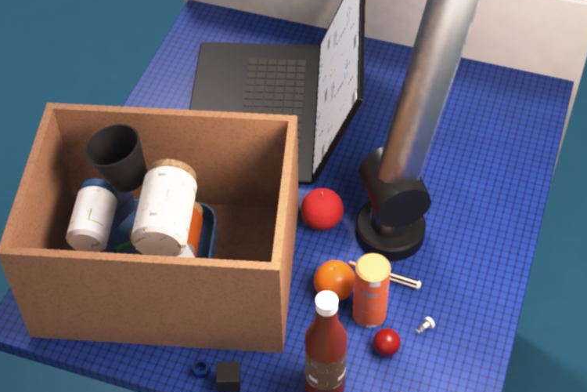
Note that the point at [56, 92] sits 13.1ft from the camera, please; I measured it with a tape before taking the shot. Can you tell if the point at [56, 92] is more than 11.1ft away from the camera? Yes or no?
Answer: yes
